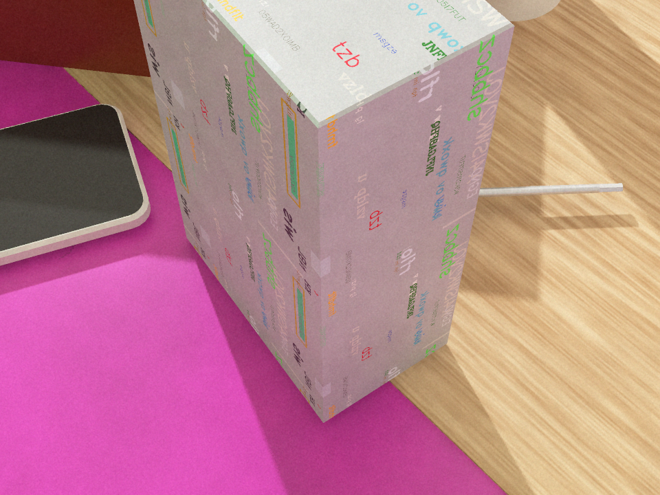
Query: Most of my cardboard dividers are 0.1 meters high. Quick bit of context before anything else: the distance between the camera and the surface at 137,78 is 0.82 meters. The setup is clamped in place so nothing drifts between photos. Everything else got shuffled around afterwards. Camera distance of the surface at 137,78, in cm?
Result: 82 centimetres
